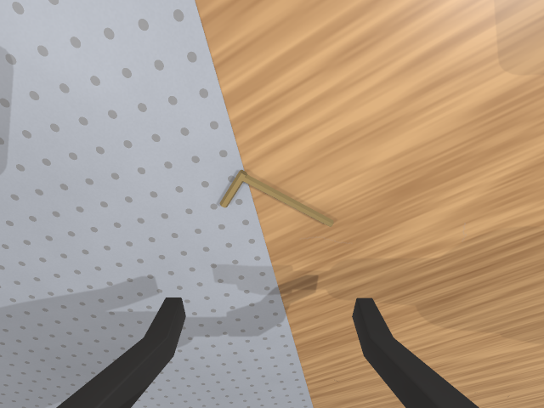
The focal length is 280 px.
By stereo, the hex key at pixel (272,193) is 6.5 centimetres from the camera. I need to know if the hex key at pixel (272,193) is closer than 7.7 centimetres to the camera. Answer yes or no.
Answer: yes
